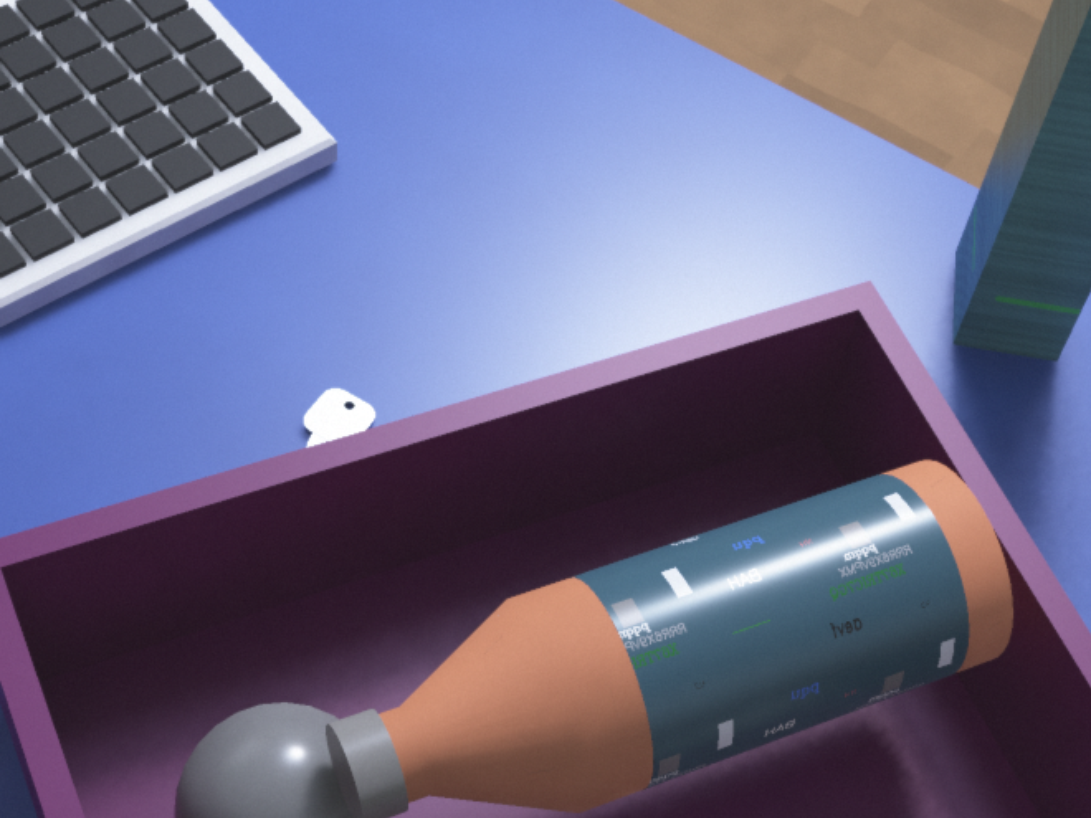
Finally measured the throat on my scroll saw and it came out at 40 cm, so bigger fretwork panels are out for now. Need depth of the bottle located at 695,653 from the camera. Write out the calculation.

Real span ≈ 20.0 cm
Edges: (338, 776), (1001, 549)
Apparent span = √((1001 - 338)² + (776 - 549)²) = 701 px
Focal length ≈ 2140 px
Depth = focal length × real span / apparent span = 2140 × 20.0 / 701 = 61.1 cm
